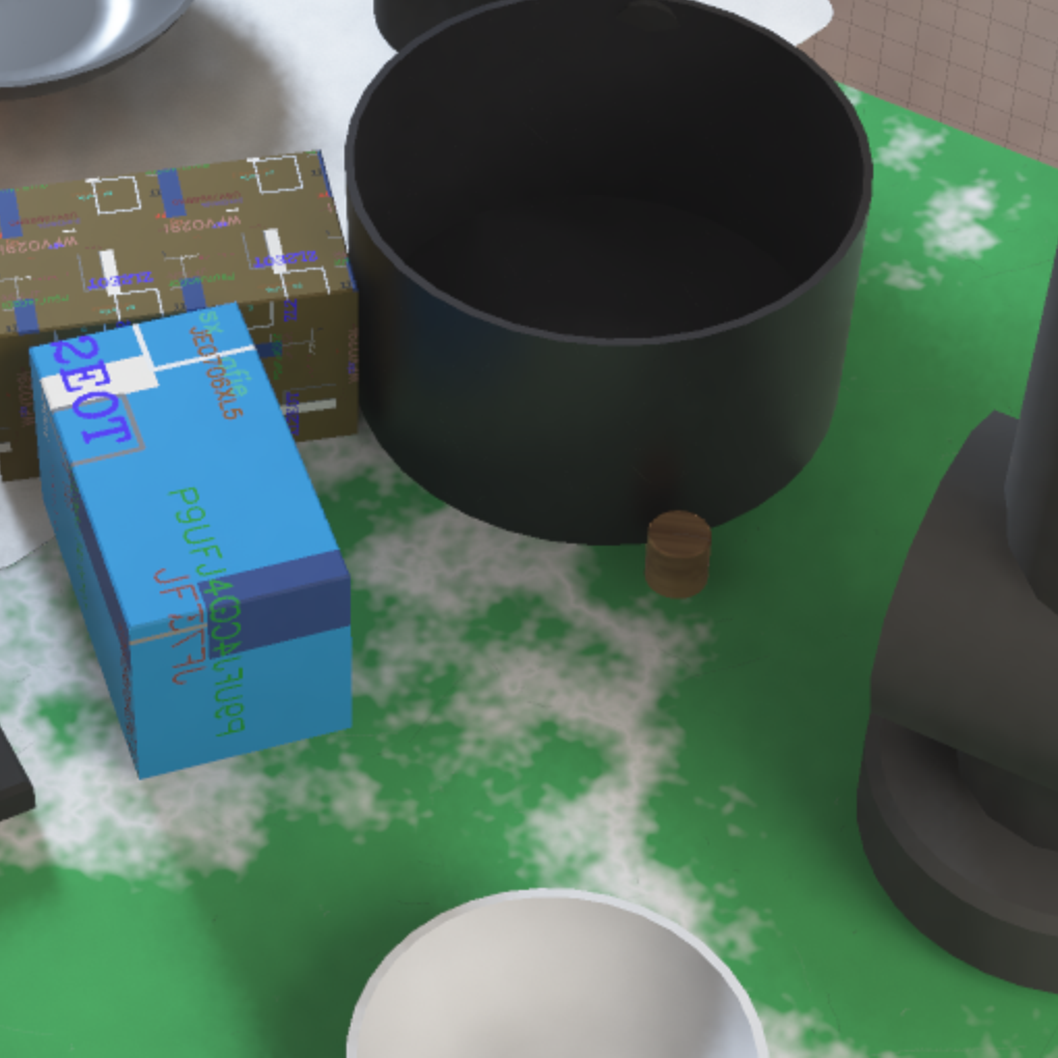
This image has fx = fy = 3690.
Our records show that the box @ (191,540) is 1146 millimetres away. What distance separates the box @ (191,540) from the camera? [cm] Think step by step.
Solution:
Distance = 114.6 cm (given)
So the depth is 114.6 cm.
